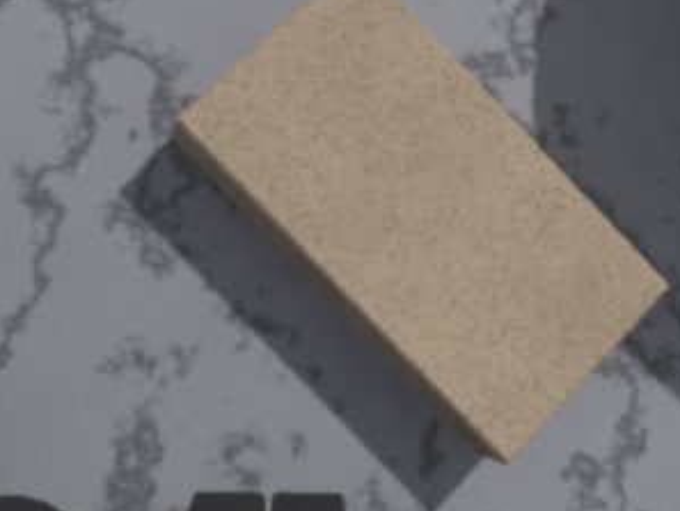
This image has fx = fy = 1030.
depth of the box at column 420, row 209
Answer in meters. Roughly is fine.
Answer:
0.2
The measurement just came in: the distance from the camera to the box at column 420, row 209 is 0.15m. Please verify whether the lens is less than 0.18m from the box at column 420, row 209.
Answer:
Yes.
